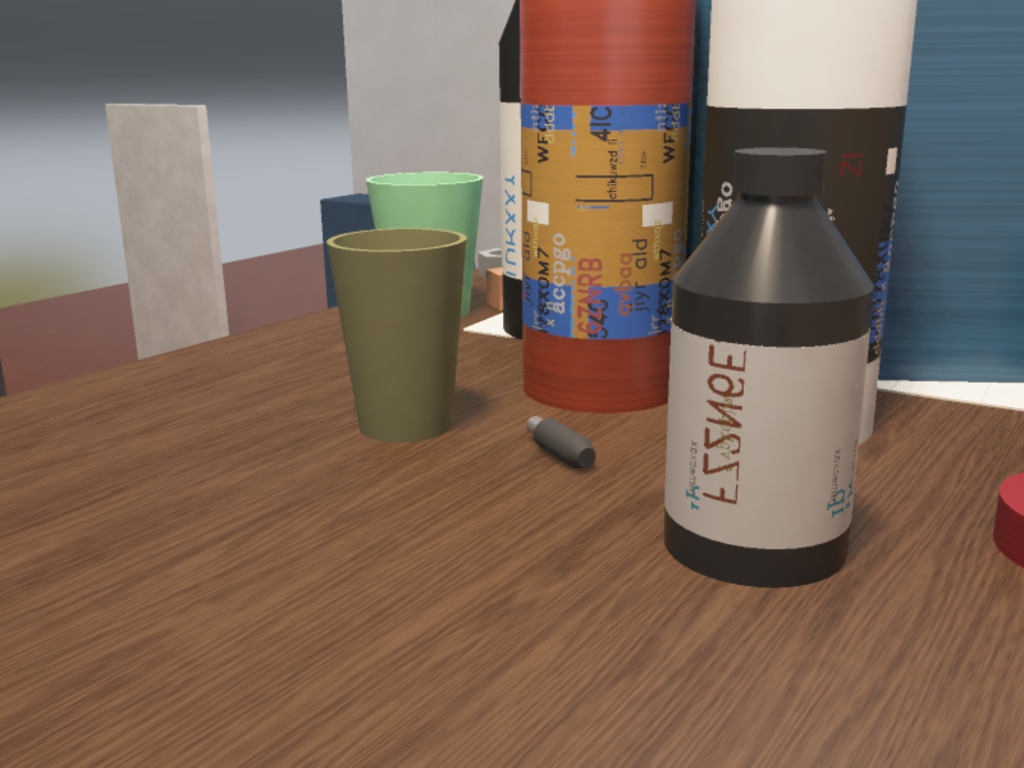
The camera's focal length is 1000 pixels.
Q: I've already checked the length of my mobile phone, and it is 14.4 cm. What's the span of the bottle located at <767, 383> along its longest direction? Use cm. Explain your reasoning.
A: Distance ≈ 33.8 cm
Edges: (748, 585), (785, 147)
Size in pixels = √((785 - 748)² + (585 - 147)²) = 440 px
Actual size = distance × size in pixels / focal length = 33.8 × 440 / 1000 = 14.9 cm
